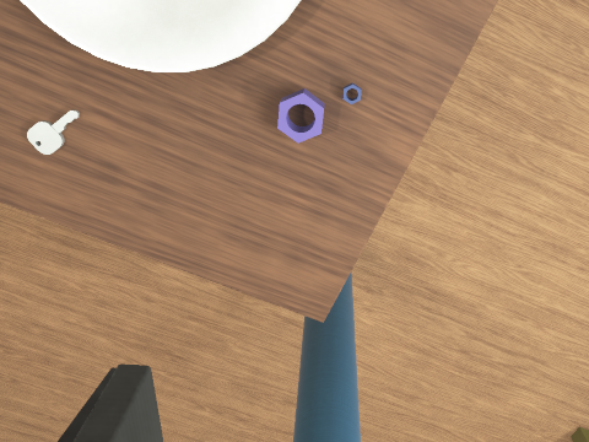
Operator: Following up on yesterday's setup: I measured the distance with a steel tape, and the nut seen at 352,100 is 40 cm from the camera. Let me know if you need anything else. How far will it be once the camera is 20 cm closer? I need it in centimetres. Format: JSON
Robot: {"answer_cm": 20}
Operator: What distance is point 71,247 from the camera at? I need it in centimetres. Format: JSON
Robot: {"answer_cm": 128.6}
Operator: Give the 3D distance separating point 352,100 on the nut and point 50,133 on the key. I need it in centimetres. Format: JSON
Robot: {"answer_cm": 24.4}
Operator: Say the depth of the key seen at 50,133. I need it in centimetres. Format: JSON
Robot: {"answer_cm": 43.2}
